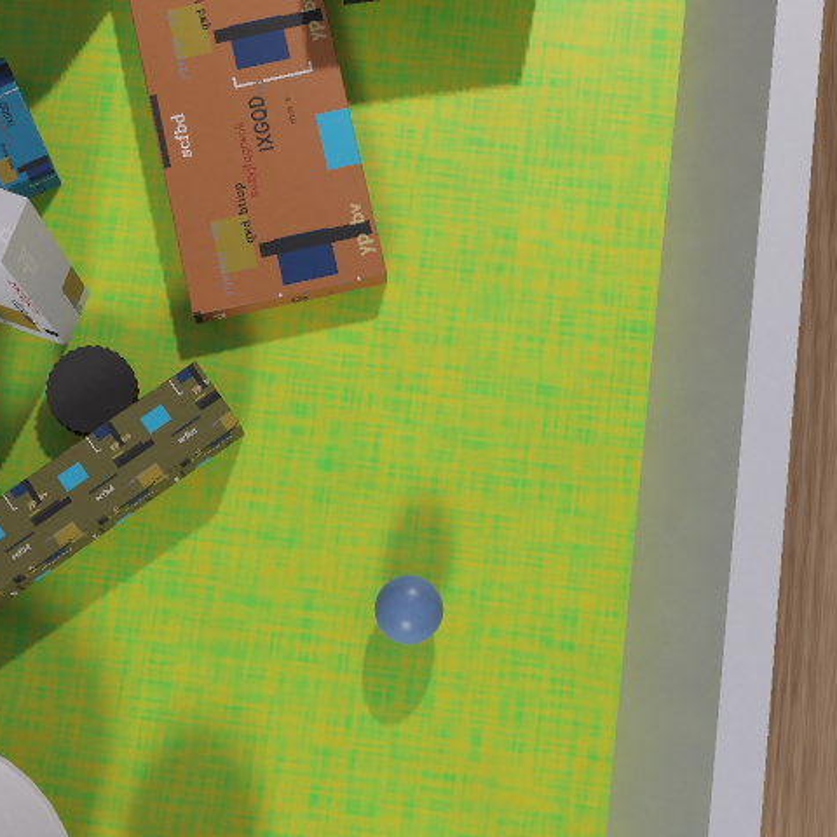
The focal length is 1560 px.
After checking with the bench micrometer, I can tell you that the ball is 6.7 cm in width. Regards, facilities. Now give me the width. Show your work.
True size = 6.7 cm (from the question)
So the width is 6.7 cm.
